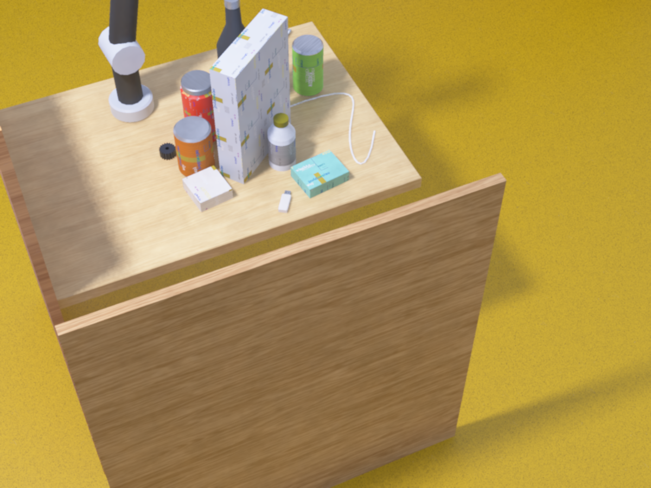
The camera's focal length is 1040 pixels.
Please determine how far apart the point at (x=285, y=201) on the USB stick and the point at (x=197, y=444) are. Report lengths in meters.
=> 0.5
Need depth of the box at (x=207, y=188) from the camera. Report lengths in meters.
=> 2.04
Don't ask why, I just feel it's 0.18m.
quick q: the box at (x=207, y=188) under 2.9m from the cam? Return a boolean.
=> True
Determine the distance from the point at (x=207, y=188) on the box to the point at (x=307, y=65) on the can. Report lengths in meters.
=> 0.36
